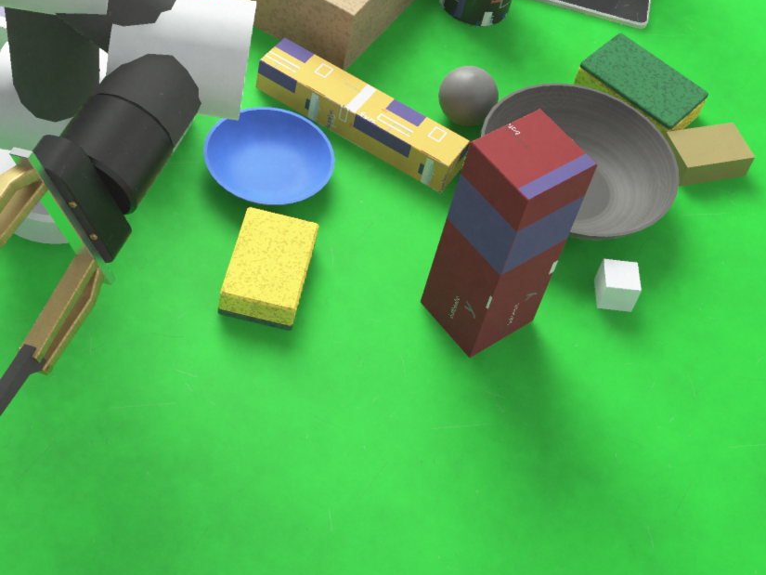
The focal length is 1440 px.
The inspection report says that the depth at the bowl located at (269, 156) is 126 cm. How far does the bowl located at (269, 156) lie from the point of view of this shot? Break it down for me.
Distance from the camera = 126.0 cm (from the question)
Answer: 126.0 cm
